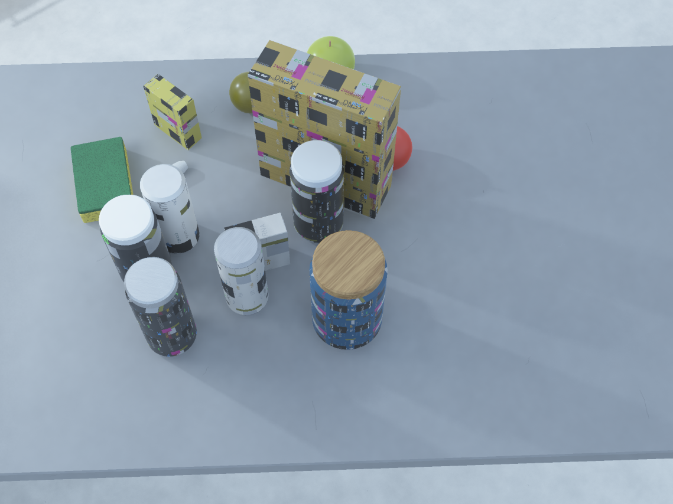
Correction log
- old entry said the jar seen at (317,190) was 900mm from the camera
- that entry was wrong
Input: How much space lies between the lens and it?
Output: about 1067mm
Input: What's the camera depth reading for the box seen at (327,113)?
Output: about 1042mm
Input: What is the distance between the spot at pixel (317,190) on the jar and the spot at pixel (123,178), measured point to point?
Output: about 283mm
